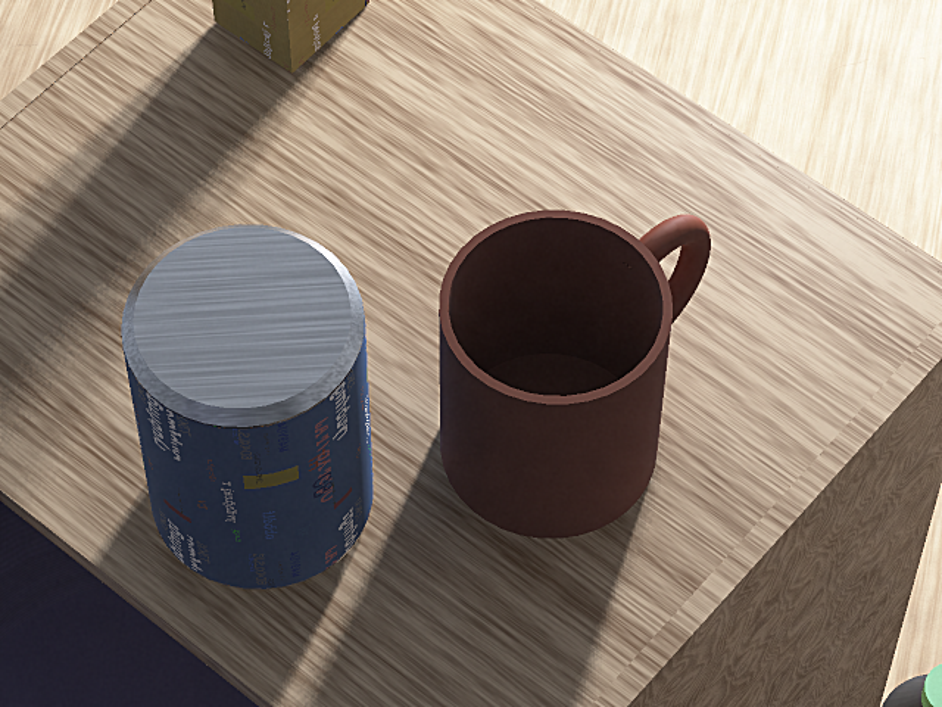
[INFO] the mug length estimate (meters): 0.11
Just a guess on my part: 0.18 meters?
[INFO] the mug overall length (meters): 0.11
